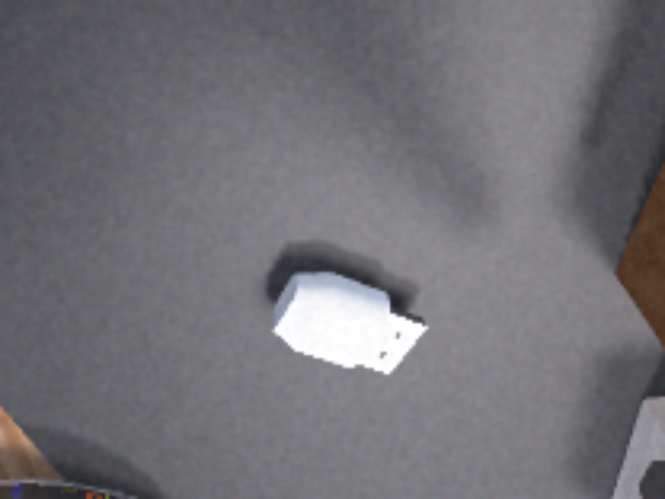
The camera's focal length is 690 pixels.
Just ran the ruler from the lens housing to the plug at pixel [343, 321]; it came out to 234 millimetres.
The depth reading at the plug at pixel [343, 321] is 234 millimetres.
